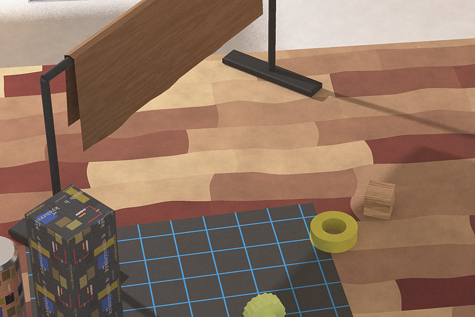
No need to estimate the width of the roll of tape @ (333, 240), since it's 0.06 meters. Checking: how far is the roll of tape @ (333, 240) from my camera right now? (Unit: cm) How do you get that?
Actual span ≈ 6.0 cm (your figure)
Opposite edges: (310, 231), (357, 232)
Apparent span = √((357 − 310)² + (232 − 231)²) = 47 px
Focal length ≈ 1410 px
Depth = focal length × actual span ÷ apparent span = 1410 × 6.0 ÷ 47 = 180.0 cm
